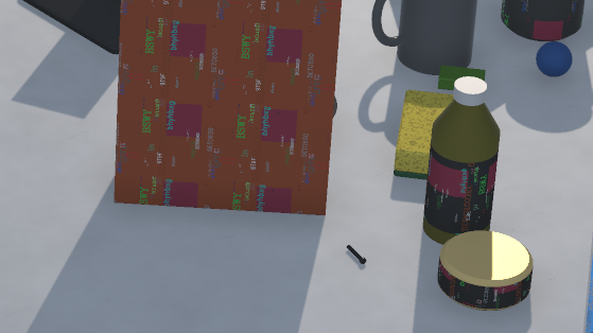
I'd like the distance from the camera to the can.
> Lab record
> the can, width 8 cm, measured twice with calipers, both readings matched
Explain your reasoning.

Real size ≈ 8.0 cm (your figure)
Endpoints: (438, 266), (532, 275)
Size in the image = √((532 − 438)² + (275 − 266)²) = 94 px
Focal length ≈ 3160 px
Depth = focal length × real size ÷ size in the image = 3160 × 8.0 ÷ 94 = 268.9 cm
